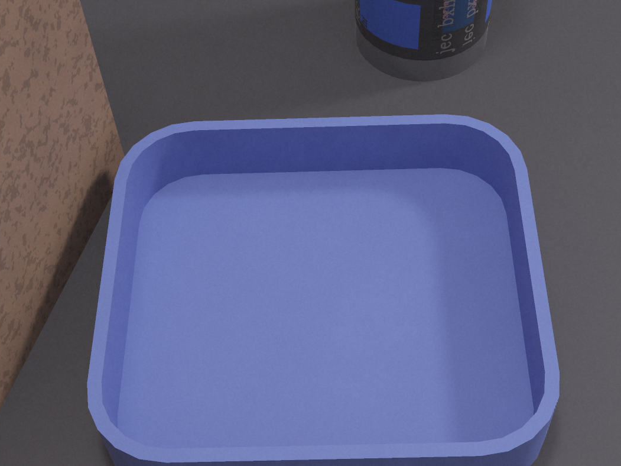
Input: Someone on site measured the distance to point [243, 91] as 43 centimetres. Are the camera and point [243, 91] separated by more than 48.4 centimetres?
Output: No
